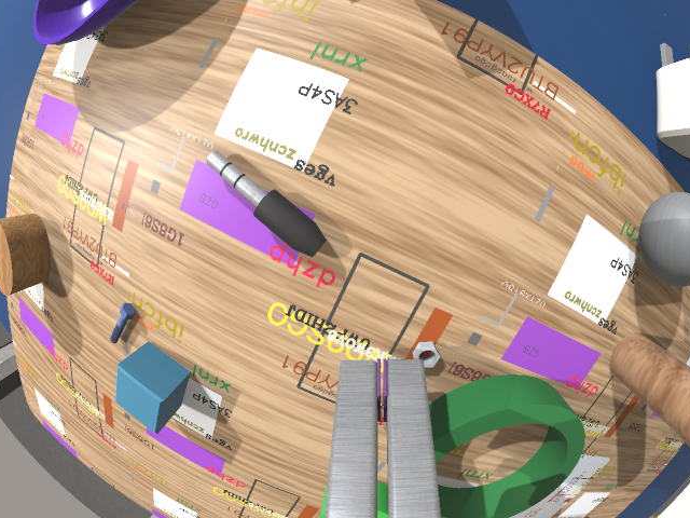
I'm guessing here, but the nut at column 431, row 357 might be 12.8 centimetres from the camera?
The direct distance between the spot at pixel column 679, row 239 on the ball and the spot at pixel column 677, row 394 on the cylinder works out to 6.5 centimetres.
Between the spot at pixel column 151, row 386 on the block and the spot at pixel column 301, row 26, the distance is 16.5 centimetres.
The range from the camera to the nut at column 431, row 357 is 12.2 centimetres.
